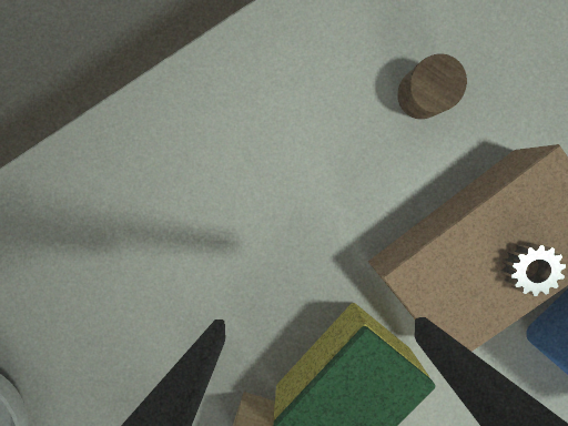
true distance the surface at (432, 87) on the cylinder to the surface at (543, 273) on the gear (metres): 0.128
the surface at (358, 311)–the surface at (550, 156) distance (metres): 0.147
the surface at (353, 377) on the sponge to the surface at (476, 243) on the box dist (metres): 0.111
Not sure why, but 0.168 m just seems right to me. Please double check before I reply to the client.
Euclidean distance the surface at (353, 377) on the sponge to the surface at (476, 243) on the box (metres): 0.111
